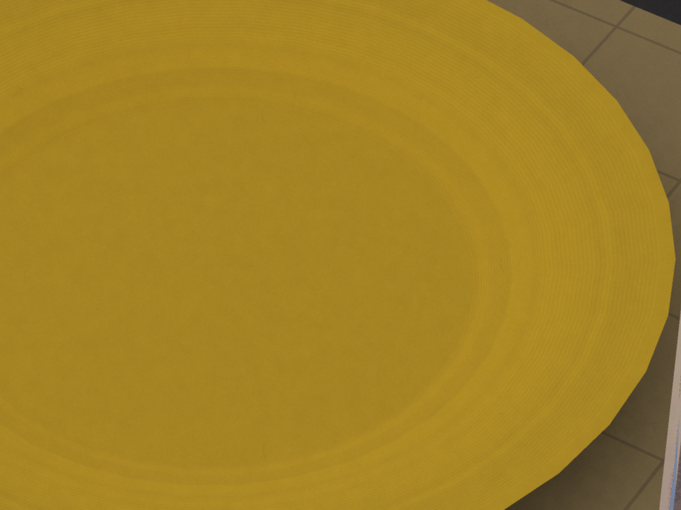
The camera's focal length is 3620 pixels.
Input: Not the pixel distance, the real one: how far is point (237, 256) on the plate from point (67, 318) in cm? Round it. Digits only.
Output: 4
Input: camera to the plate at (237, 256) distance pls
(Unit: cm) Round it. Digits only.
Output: 77
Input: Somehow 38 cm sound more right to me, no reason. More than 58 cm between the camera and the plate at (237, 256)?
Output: Yep
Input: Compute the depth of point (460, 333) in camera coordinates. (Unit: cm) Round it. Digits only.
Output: 75
